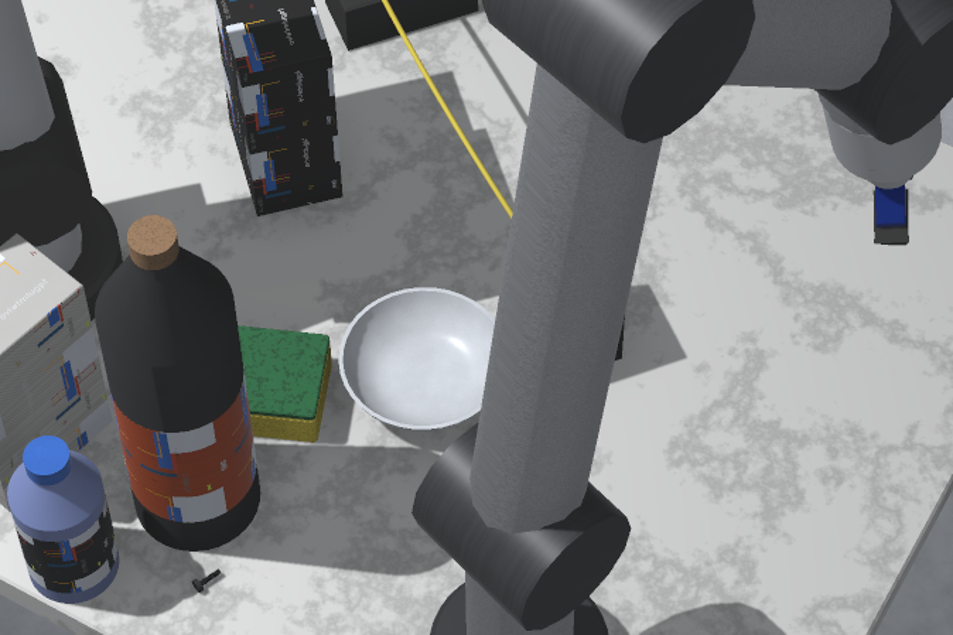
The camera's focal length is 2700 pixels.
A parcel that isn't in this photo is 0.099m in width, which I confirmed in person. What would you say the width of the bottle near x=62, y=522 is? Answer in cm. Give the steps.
Distance from the camera: about 177.5 cm
Endpoints: (18, 530), (108, 507)
Span in pixels = sqrt((108 - 18)^2 + (530 - 507)^2) = 93 px
Physical span = distance from the camera * span in pixels / focal length = 177.5 * 93 / 2700 = 6.1 cm
